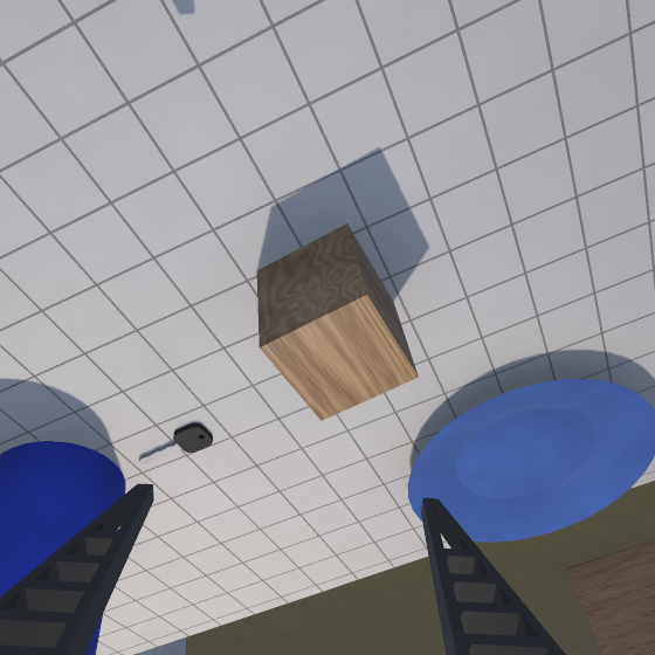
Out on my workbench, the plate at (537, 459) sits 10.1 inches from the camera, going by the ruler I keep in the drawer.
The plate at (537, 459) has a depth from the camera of 10.1 inches.
